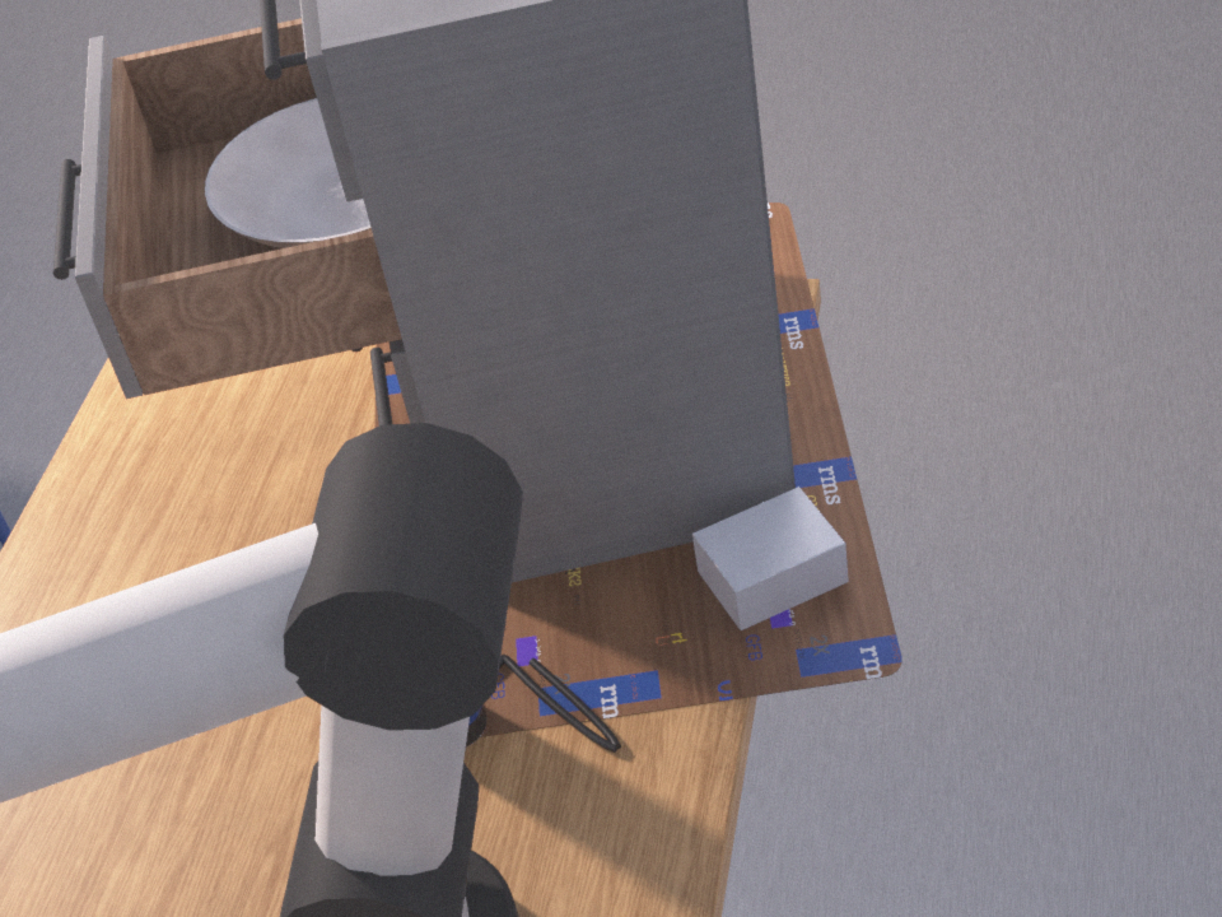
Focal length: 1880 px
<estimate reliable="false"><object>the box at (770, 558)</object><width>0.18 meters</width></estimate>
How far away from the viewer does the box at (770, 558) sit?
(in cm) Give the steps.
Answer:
Actual size ≈ 10.0 cm
Edges: (708, 585), (832, 529)
Apparent size = sqrt((832 - 708)^2 + (585 - 529)^2) = 136 px
Depth = focal length * actual size / apparent size = 1880 * 10.0 / 136 = 138.2 cm
